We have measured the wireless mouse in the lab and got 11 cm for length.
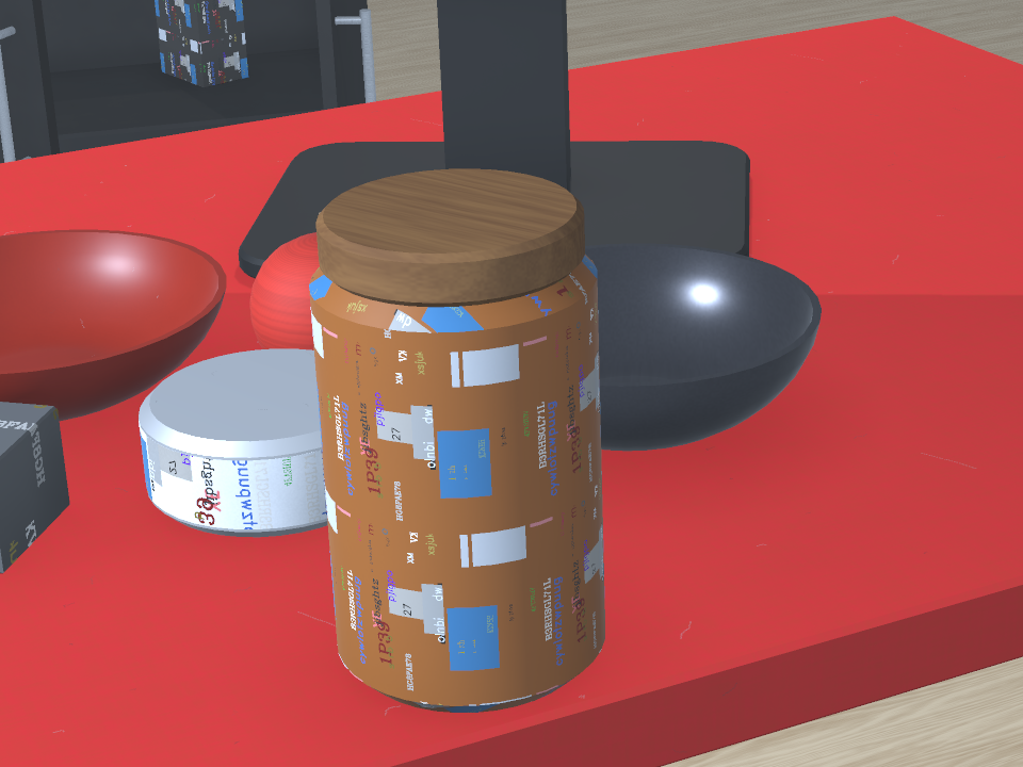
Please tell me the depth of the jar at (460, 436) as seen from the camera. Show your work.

Real size ~ 15.3 cm
Edge pixels: (450, 170), (463, 712)
Apparent size = sqrt((463 - 450)**2 + (712 - 170)**2) = 542 px
Focal length ~ 2240 px
Depth = focal length * real size / apparent size = 2240 * 15.3 / 542 = 63.2 cm
